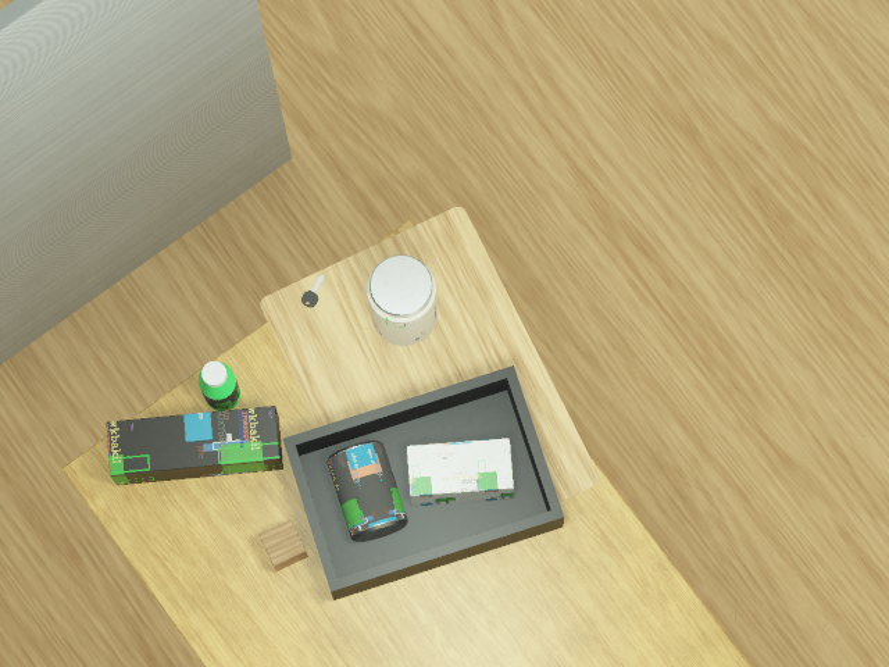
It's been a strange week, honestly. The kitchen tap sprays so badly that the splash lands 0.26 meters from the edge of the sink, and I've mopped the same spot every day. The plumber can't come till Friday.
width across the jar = 0.08 meters
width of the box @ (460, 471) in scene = 0.08 meters
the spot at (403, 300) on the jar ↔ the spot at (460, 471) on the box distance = 0.22 meters
